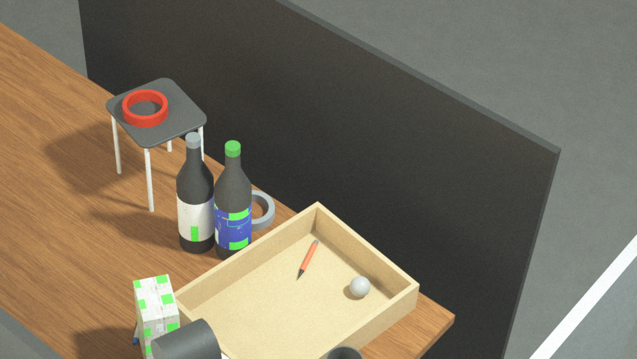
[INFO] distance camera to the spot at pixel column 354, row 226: 288 cm
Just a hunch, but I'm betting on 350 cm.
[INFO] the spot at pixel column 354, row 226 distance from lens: 288 cm
